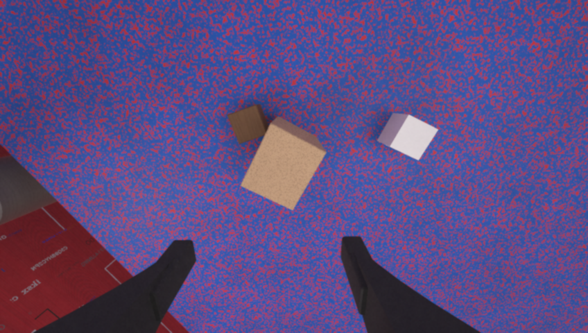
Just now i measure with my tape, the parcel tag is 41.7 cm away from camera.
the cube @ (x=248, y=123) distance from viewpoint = 23.1 cm
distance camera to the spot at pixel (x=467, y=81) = 25 cm
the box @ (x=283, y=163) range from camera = 18.3 cm
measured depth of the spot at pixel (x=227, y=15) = 23 cm
